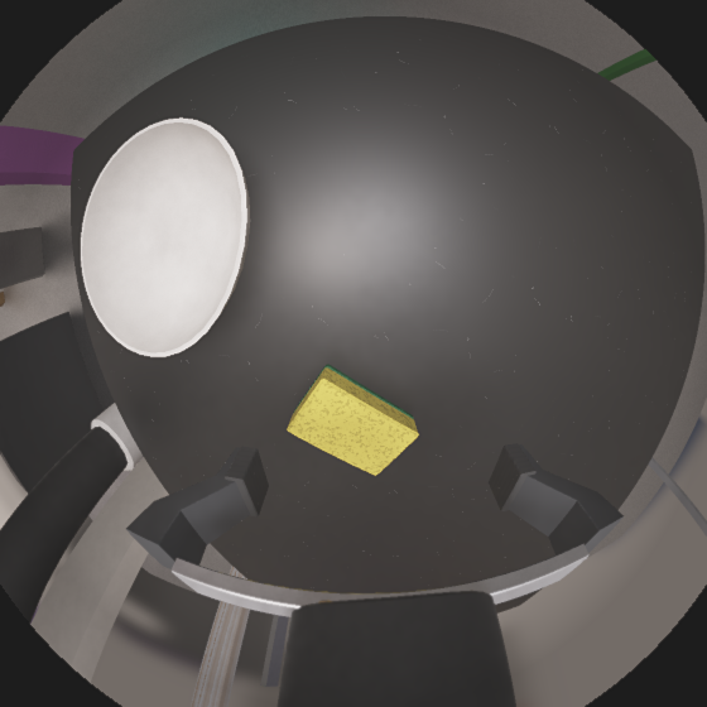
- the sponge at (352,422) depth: 7.4in
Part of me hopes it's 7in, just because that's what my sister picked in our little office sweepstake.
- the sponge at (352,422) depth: 7.4in
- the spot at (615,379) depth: 7.9in
